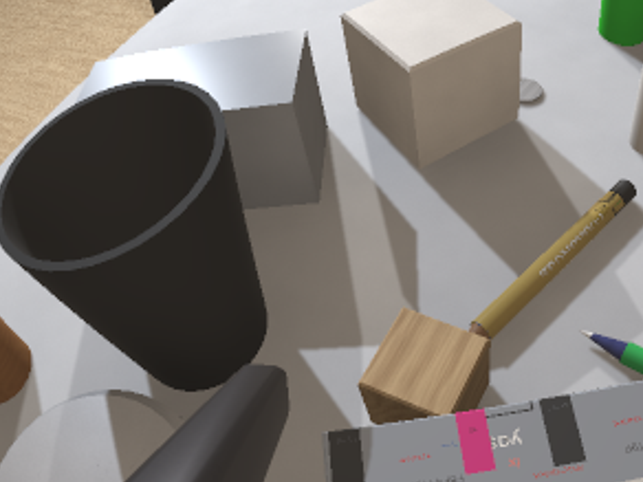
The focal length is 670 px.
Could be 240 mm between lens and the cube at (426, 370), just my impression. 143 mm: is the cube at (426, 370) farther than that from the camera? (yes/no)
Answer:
Yes
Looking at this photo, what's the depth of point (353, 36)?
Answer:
282 mm
